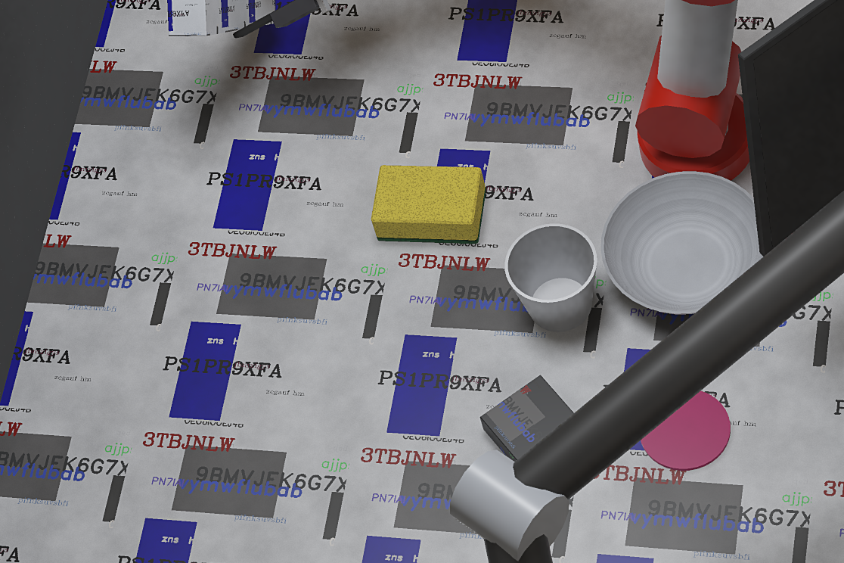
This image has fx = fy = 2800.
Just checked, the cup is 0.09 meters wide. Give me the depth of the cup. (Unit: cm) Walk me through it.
Actual span ≈ 9.0 cm (as stated)
Edge pixels: (505, 271), (593, 282)
Span in the image = √((593 − 505)² + (282 − 271)²) = 89 px
Depth = focal length × actual span ÷ span in the image = 2800 × 9.0 ÷ 89 = 283.1 cm
